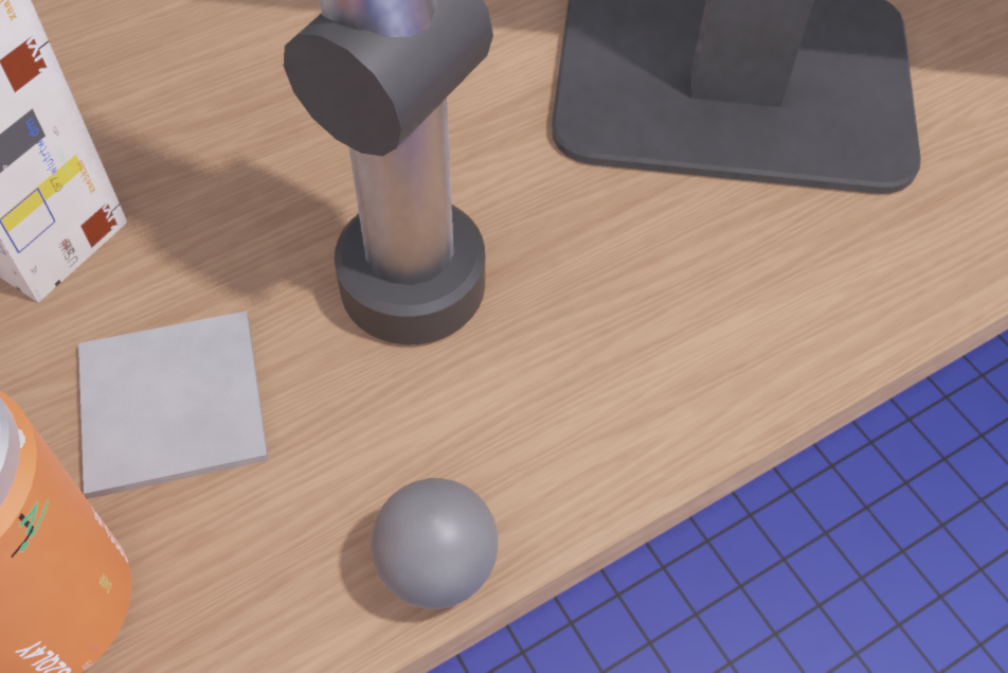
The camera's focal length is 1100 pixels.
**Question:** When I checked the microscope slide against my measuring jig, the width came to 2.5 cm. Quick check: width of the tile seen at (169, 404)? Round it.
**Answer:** roughly 9 cm

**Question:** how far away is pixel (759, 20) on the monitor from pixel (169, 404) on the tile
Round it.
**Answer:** roughly 38 cm

